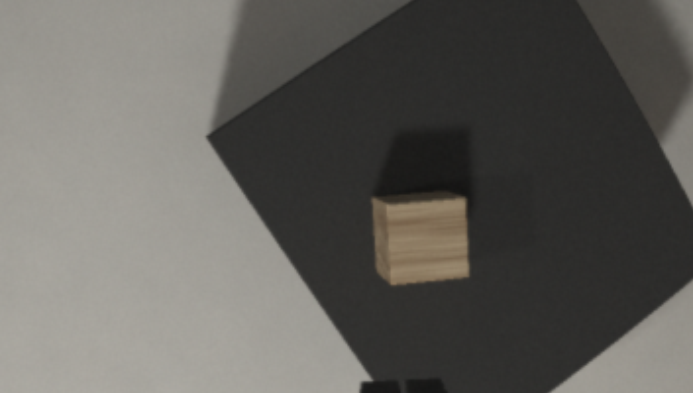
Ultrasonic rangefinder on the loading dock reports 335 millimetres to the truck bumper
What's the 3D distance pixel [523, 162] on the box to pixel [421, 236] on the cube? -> roughly 44 millimetres
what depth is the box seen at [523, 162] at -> 231 millimetres, roughly.
